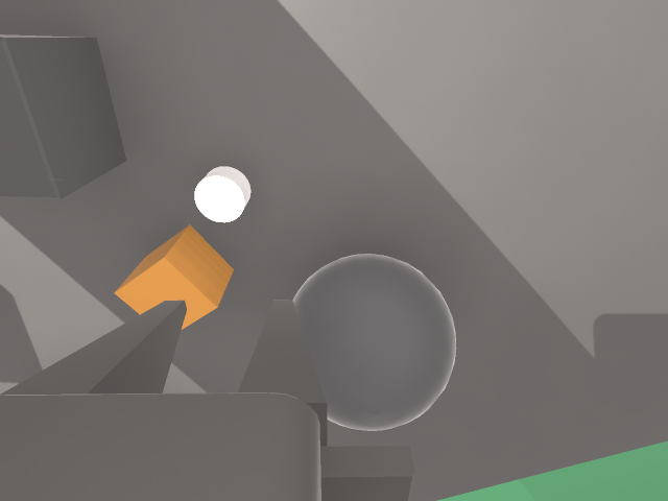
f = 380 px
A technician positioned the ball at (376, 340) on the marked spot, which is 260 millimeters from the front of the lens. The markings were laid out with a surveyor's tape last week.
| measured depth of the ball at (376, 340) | 260 millimeters |
